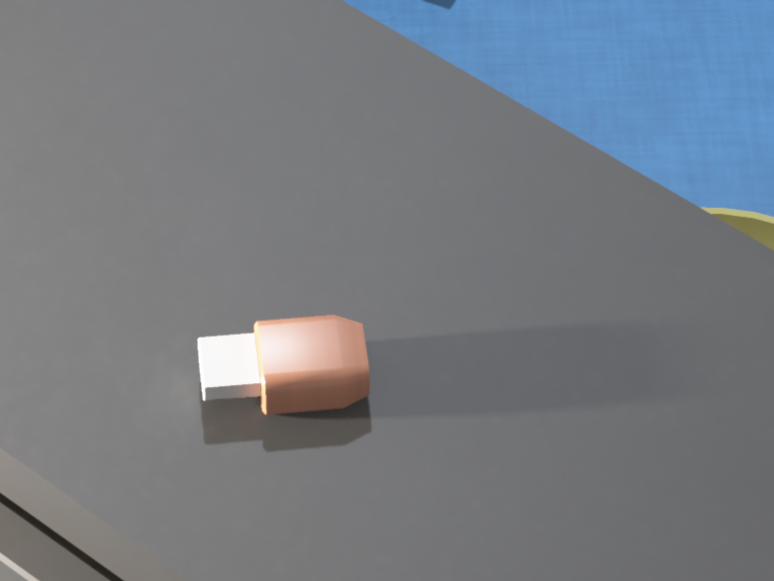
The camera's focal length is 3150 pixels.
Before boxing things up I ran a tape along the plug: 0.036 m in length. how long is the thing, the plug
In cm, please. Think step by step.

Physical size = 3.6 cm, as given
Answer: 3.6 cm
